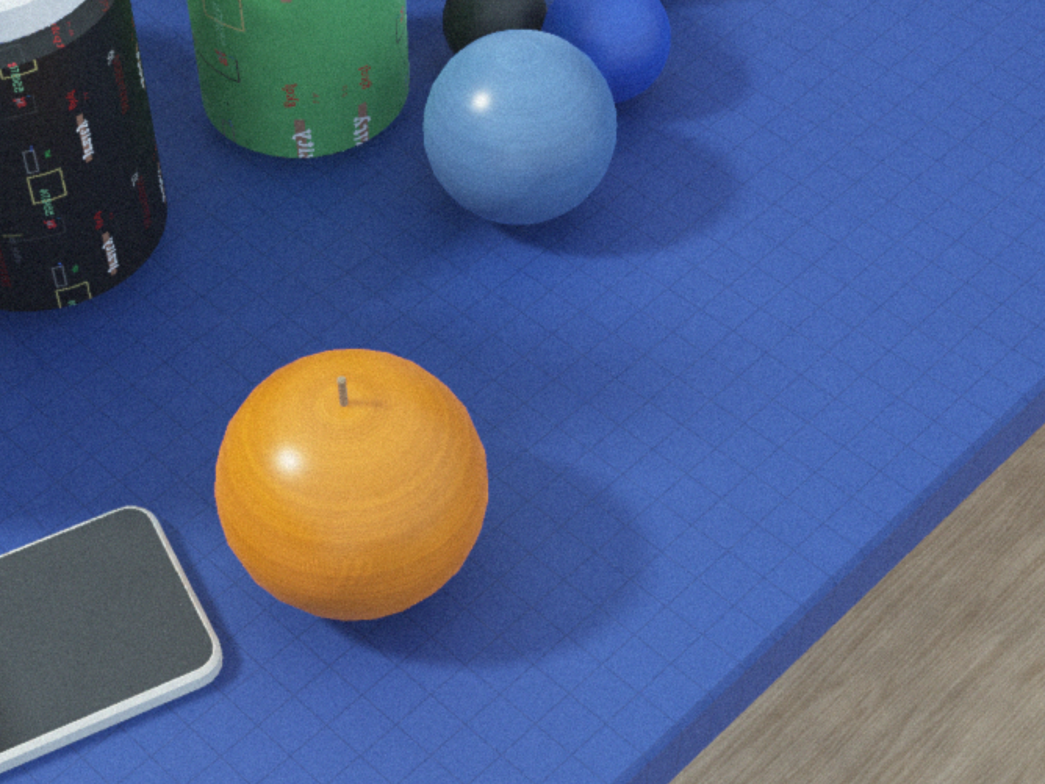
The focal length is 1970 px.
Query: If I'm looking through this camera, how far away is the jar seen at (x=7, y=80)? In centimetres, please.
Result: 59.6 cm.
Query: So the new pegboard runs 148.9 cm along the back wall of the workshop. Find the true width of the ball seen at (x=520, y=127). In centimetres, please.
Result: 6.4 cm.
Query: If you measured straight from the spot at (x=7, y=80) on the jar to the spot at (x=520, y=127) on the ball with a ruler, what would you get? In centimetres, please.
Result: 16.7 cm.
